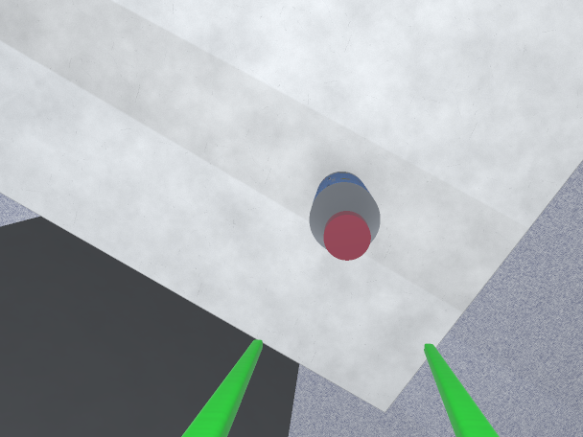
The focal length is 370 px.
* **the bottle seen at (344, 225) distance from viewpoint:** 22.9 centimeters.
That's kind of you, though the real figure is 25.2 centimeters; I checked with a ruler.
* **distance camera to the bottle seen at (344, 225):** 25.2 centimeters.
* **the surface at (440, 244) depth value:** 43.8 centimeters.
